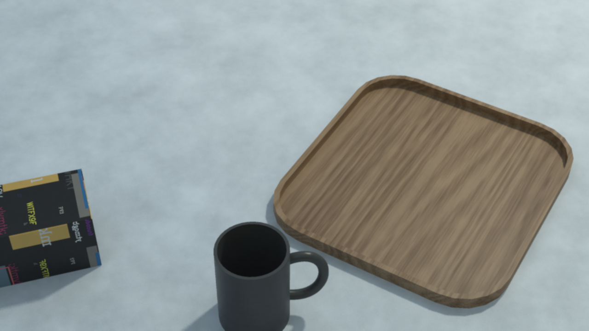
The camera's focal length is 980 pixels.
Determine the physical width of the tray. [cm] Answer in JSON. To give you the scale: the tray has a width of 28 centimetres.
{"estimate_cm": 28}
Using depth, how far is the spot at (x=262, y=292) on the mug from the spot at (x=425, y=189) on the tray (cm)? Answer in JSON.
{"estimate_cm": 28.6}
